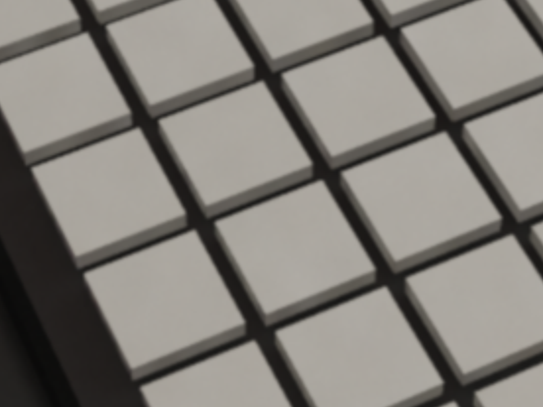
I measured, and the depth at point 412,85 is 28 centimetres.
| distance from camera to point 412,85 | 28 centimetres. |
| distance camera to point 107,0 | 28.9 centimetres. |
